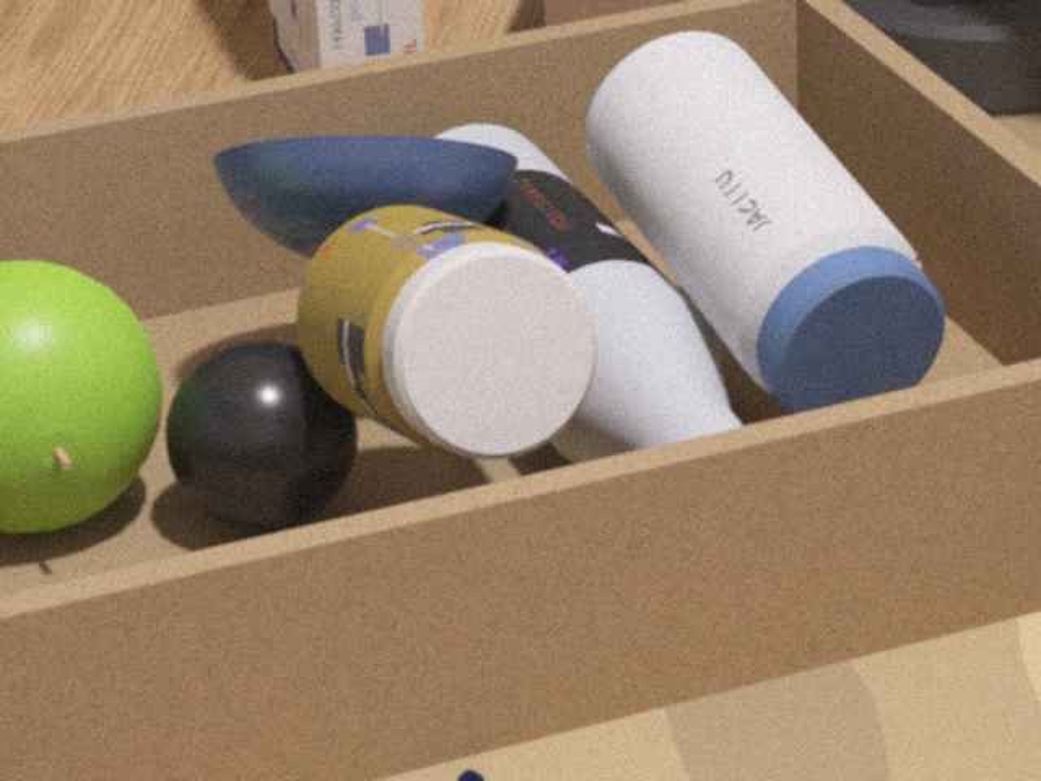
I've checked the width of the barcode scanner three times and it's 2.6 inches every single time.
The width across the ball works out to 2 inches.
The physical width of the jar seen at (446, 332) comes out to 2.4 inches.
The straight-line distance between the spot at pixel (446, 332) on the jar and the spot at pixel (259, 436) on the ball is 3.8 inches.
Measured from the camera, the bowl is 44.6 inches away.
